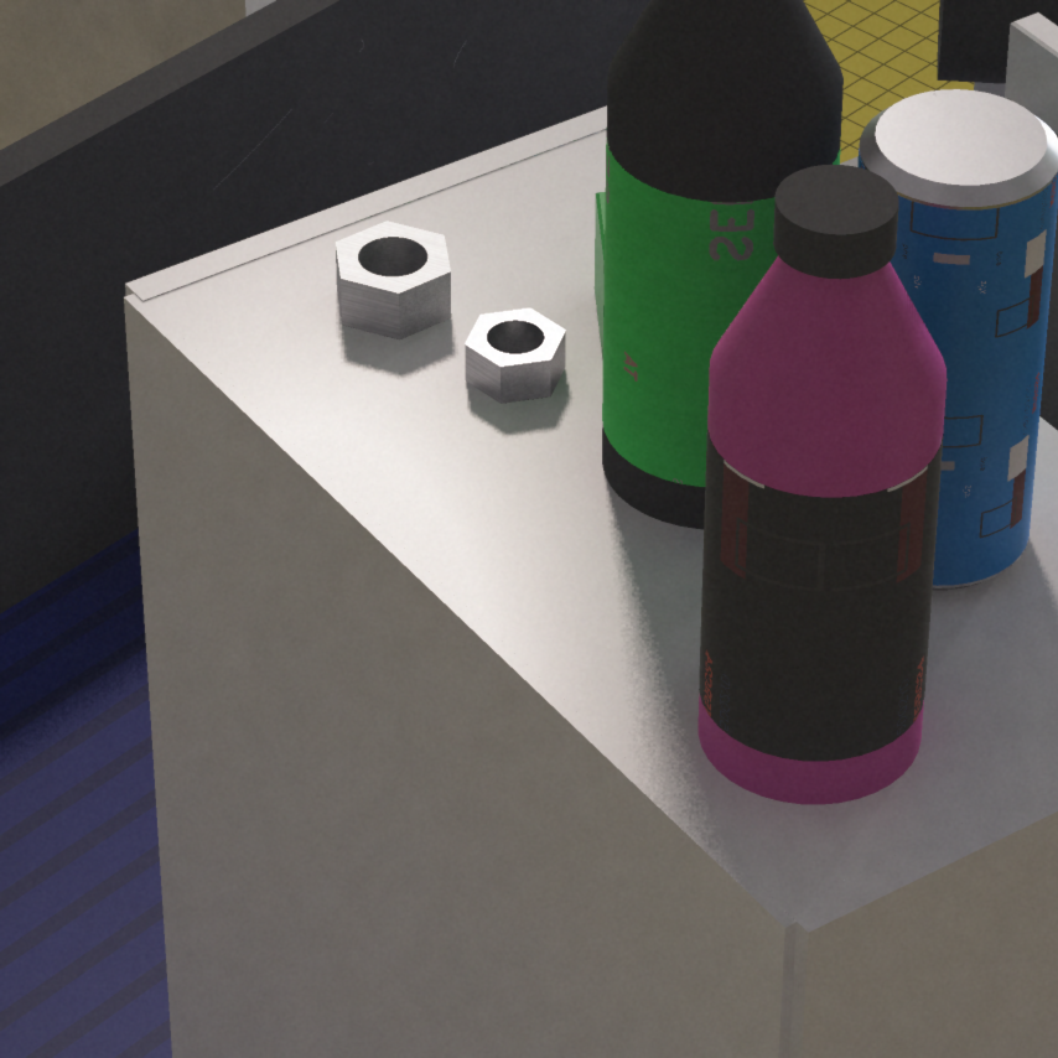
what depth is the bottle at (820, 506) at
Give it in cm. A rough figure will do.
approximately 115 cm
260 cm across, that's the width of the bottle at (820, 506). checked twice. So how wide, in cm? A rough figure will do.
260 cm can't be right. It looks like about 6 cm.
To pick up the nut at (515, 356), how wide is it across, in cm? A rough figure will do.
approximately 3 cm
